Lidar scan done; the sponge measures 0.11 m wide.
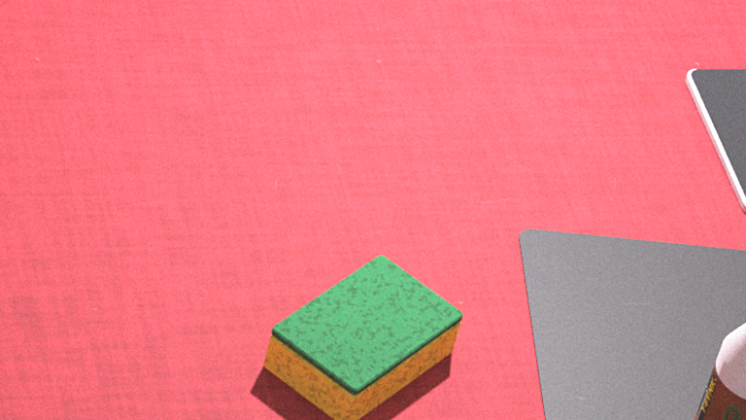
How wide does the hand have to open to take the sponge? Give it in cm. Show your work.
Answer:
Real size = 11.0 cm (given)
So the width is 11.0 cm.
